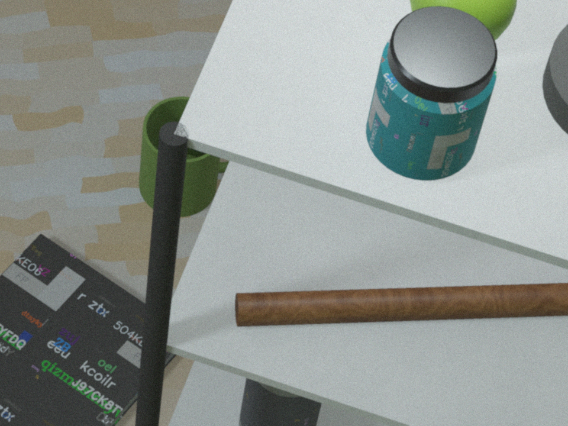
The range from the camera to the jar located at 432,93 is 4 feet.
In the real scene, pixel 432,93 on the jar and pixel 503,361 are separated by 1.2 feet, point to point.
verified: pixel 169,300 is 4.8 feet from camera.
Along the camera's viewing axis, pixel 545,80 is 4.4 feet out.
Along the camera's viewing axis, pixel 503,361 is 5.1 feet out.
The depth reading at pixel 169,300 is 4.8 feet.
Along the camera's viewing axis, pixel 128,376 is 5.9 feet out.
